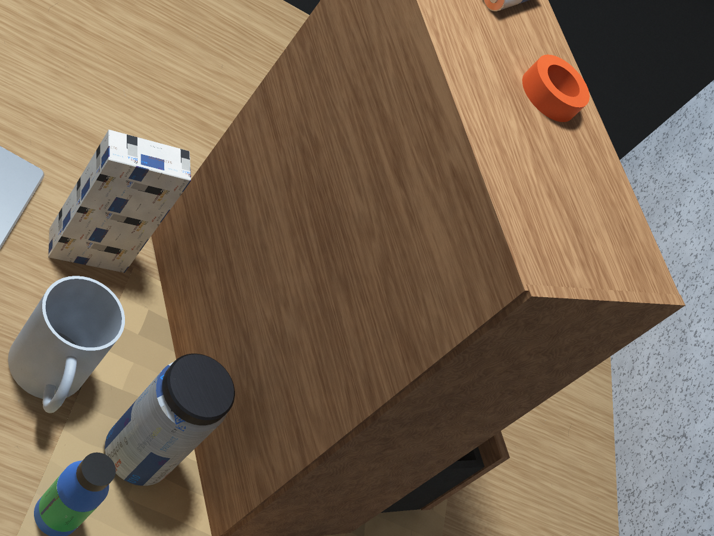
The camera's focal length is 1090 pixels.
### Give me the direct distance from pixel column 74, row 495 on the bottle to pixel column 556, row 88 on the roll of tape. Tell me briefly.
The distance is about 52 centimeters.

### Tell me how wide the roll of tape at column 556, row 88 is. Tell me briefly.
5.1 centimeters, roughly.

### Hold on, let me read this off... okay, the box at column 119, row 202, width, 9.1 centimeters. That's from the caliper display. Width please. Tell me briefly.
According to the information above, 9.1 centimeters.

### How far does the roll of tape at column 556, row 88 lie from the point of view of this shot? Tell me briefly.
The depth is 85.1 centimeters.

